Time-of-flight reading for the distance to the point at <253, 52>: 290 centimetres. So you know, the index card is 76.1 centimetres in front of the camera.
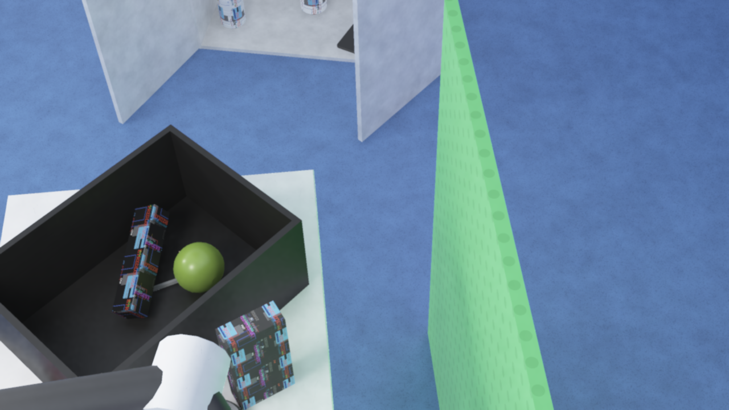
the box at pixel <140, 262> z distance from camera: 160.4 centimetres.
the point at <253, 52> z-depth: 290 centimetres.
